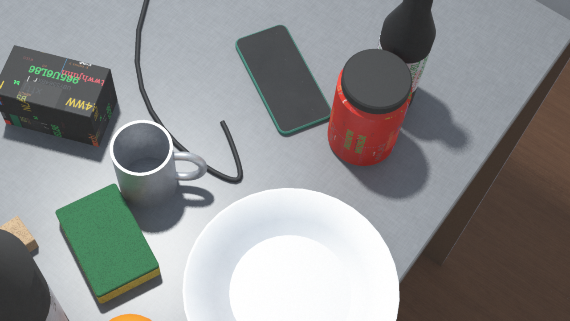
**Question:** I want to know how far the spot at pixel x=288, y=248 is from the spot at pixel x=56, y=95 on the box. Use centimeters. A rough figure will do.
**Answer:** Approx. 32 cm

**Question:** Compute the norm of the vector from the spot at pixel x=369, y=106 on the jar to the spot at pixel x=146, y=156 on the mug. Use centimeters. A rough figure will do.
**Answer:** Approx. 28 cm

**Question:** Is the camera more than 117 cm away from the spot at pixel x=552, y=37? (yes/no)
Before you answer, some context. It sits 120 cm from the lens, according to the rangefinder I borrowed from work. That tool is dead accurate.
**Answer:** Yes

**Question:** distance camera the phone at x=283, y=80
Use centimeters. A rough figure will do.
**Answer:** Approx. 114 cm

